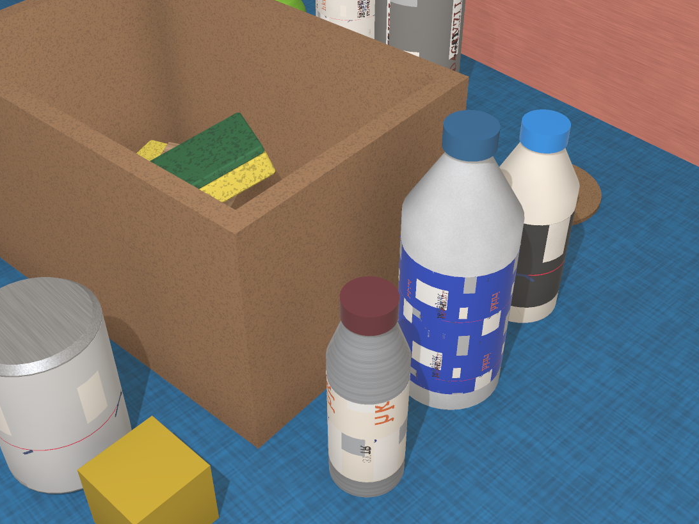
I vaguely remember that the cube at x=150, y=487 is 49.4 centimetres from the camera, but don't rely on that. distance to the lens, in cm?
It's roughly 47.3 centimetres from the lens.

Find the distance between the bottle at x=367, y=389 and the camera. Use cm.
Looks like 46.4 centimetres.

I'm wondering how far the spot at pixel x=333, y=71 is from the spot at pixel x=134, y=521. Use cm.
About 31.9 centimetres, straight-line.

